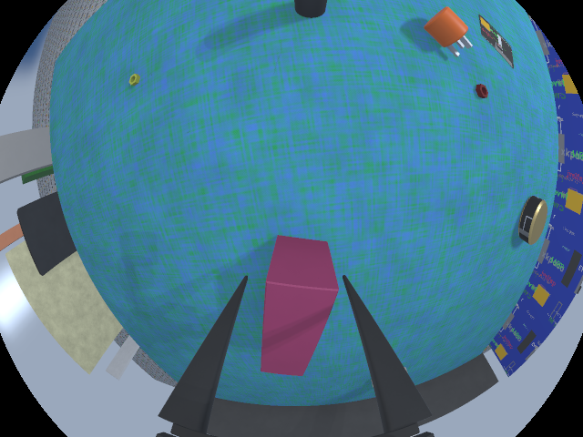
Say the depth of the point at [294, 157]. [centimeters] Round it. 17 centimetres
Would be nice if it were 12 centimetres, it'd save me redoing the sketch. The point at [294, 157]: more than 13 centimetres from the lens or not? Yes
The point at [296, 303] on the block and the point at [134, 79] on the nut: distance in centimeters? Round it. 29 centimetres
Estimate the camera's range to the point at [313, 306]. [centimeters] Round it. 13 centimetres
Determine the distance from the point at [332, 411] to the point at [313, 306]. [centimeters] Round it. 59 centimetres
